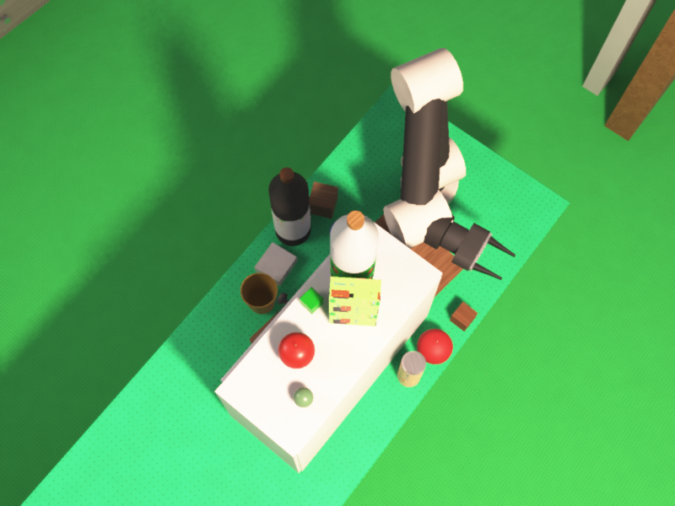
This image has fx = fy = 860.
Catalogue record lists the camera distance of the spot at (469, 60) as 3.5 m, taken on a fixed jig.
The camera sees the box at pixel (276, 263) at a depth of 2.39 m.
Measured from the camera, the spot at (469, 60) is 3.5 m away.
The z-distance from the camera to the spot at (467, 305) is 2.33 m.
